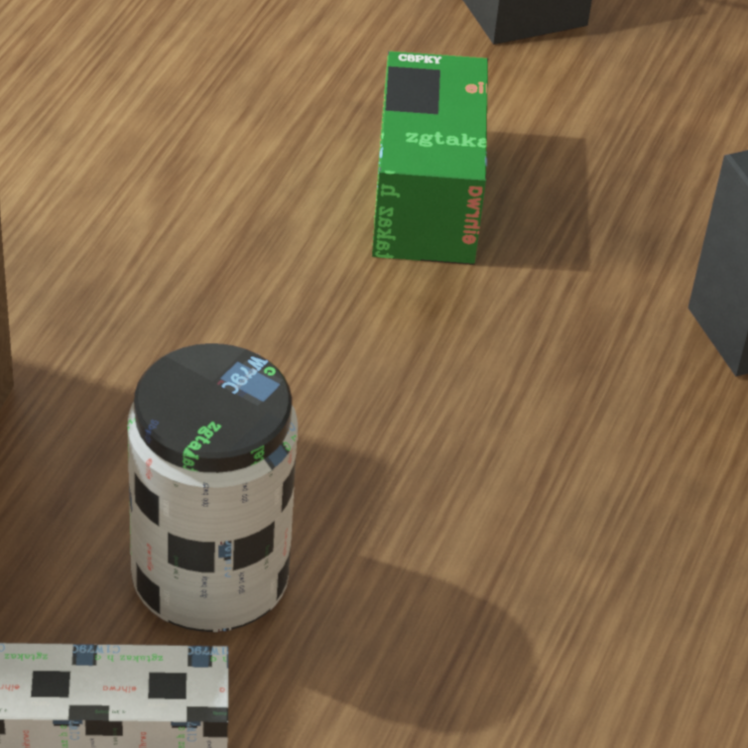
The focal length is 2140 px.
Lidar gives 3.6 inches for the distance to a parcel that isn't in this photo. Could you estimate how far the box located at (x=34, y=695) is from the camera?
The depth of the box located at (x=34, y=695) is 43 inches.
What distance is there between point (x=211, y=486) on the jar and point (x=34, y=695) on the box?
The direct distance between point (x=211, y=486) on the jar and point (x=34, y=695) on the box works out to 5.6 inches.
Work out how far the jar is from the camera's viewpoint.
The camera sees the jar at a depth of 42.3 inches.
